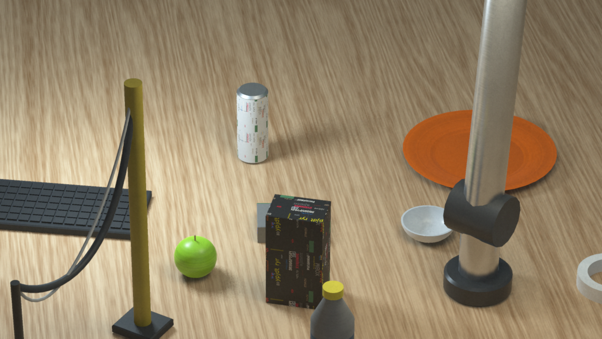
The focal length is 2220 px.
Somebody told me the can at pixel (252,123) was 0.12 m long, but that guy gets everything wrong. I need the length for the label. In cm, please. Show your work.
Distance from the camera ≈ 374.3 cm
Edges: (252, 82), (252, 163)
Size in pixels = 163 − 82 = 81 px
Actual size = distance from the camera × size in pixels / focal length = 374.3 × 81 / 2220 = 13.7 cm
